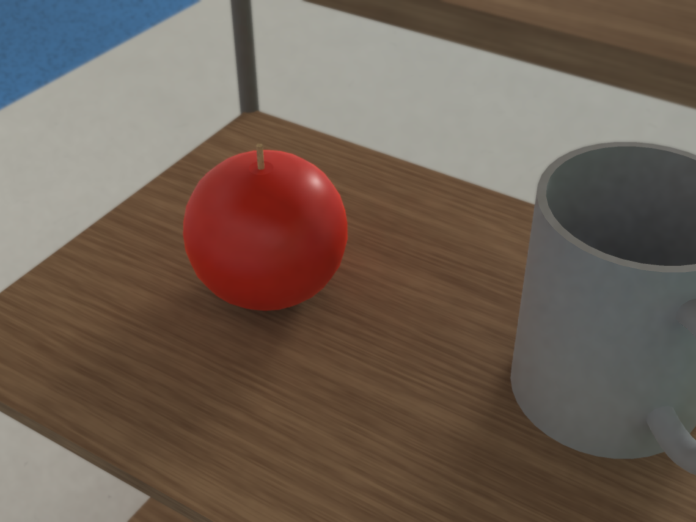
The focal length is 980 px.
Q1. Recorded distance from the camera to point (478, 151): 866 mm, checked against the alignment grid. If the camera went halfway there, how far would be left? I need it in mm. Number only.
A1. 433

